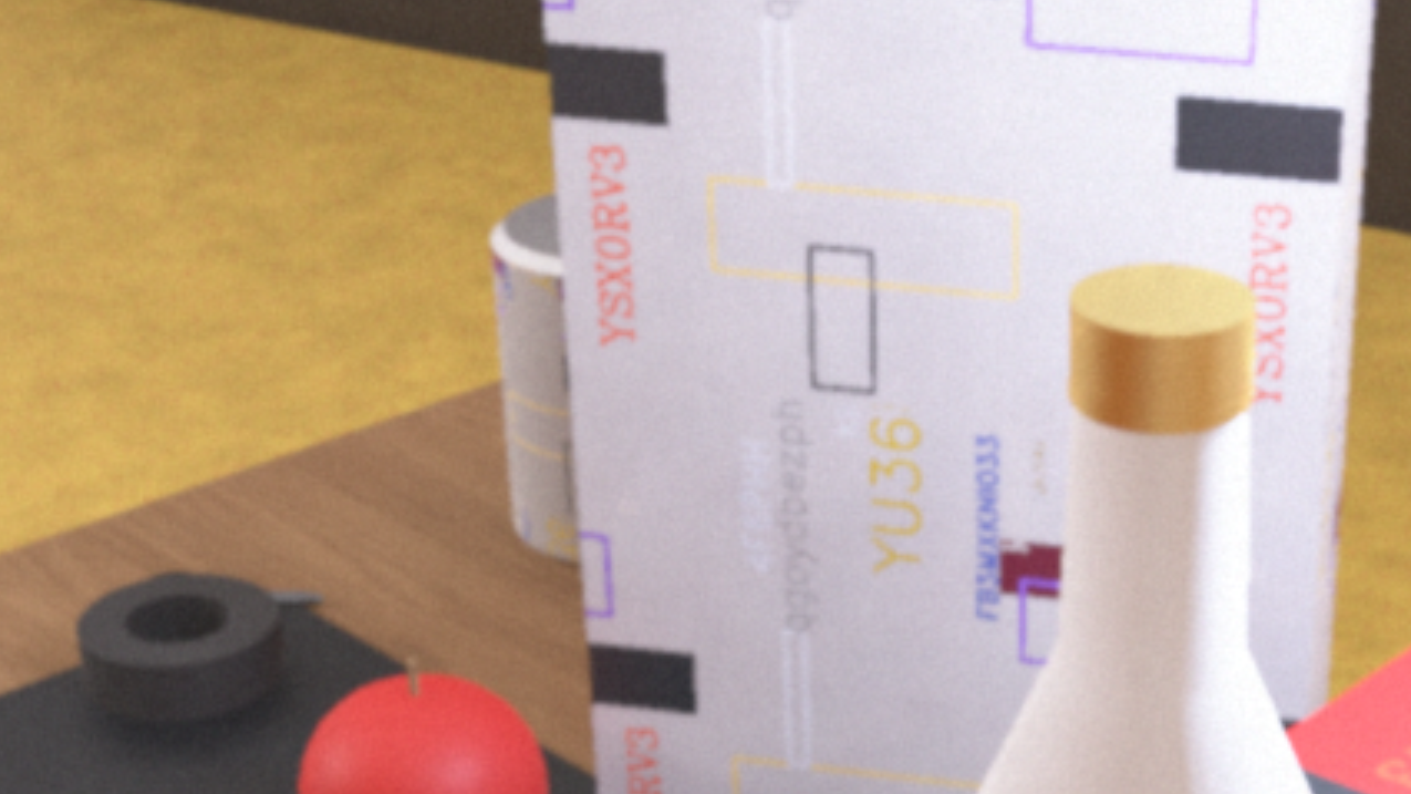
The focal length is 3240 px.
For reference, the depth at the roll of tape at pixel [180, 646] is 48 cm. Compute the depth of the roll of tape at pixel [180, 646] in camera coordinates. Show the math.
Depth = 48.0 cm (given)
No estimate is needed, so the answer is 48.0 cm.
